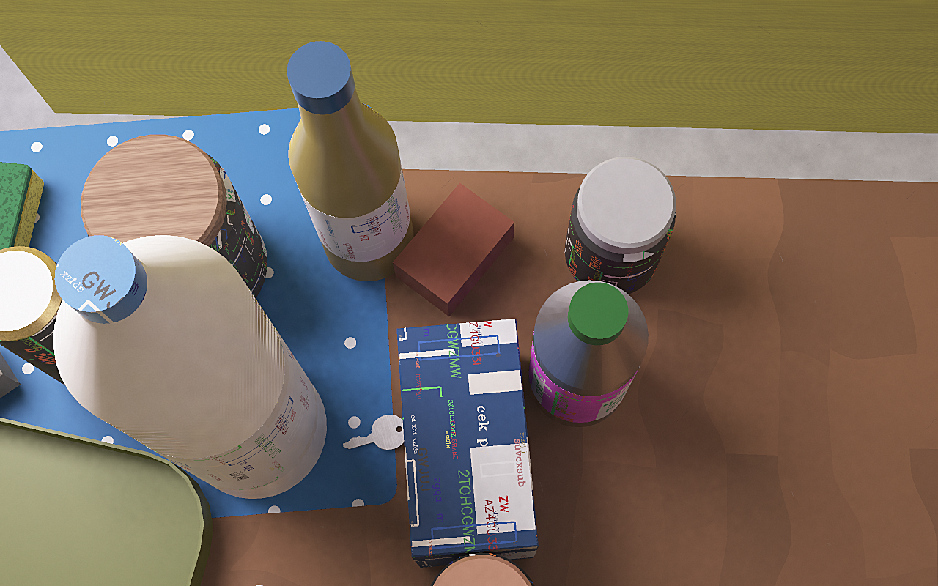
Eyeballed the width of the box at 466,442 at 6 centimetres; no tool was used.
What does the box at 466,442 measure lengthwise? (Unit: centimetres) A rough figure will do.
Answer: 13
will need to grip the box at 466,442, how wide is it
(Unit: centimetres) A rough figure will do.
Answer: 7
